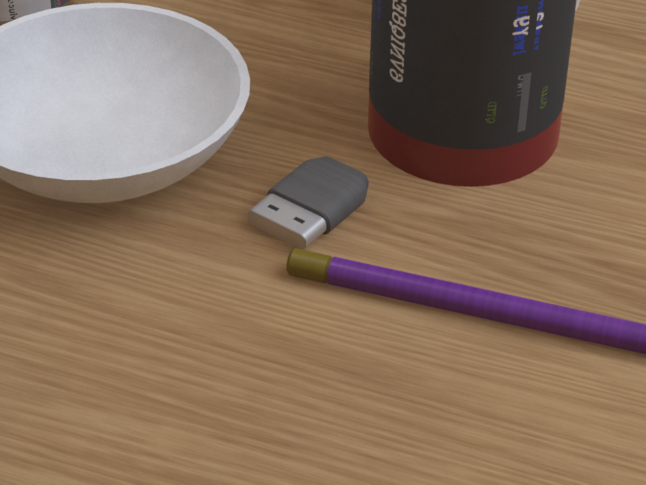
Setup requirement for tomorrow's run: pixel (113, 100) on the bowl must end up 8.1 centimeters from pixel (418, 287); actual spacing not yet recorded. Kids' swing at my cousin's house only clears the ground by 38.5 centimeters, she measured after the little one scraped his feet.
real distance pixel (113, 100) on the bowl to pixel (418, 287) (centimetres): 14
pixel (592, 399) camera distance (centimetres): 48.5
